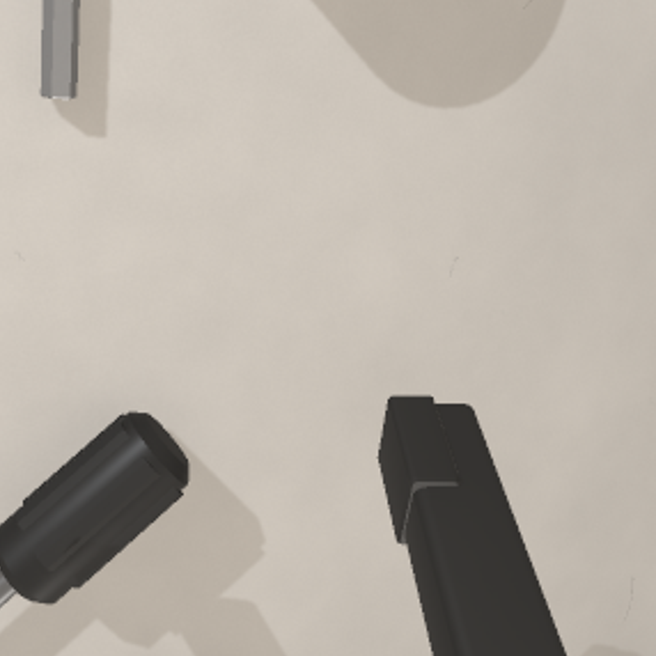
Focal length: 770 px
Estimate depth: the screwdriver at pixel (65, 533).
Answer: The depth is 6.9 inches.
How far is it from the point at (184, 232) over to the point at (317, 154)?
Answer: 1.6 inches or so.
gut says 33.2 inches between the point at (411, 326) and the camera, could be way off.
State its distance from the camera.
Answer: I'd estimate 9 inches.
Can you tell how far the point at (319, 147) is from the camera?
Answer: About 7.6 inches from the camera.
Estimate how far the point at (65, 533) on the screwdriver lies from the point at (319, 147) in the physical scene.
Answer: Looks like 4.4 inches.
